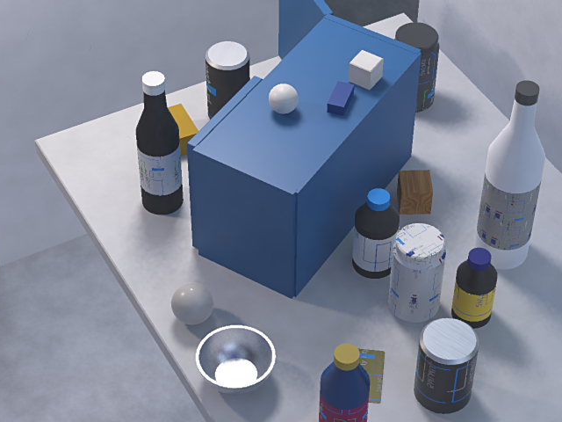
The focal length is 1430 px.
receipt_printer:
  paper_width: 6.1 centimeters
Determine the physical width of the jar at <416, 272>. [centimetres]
7
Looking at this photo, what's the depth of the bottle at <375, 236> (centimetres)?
192
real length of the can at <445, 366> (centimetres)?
13
